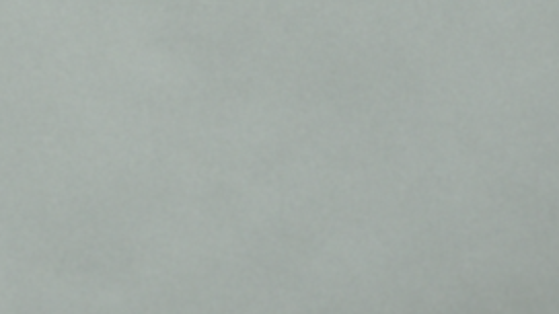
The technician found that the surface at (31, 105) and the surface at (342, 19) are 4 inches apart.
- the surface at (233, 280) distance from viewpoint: 18.5 inches
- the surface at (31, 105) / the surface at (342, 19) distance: 4 inches
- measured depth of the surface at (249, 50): 15.9 inches
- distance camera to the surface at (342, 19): 15.6 inches
